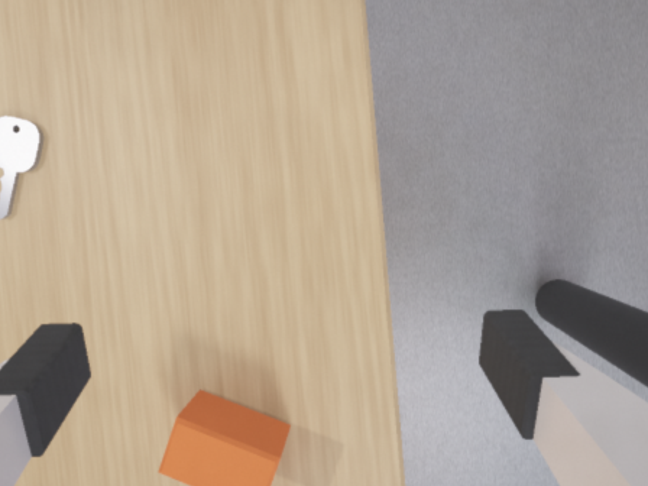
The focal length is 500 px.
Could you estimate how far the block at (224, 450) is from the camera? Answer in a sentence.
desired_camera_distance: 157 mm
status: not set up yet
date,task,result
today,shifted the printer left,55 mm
The z-distance from the camera to the block at (224, 450) is 192 mm.
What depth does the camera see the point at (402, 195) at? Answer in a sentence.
The point at (402, 195) has a depth from the camera of 1011 mm.
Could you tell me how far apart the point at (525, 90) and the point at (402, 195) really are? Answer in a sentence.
From the point at (525, 90) to the point at (402, 195) it is 312 mm.
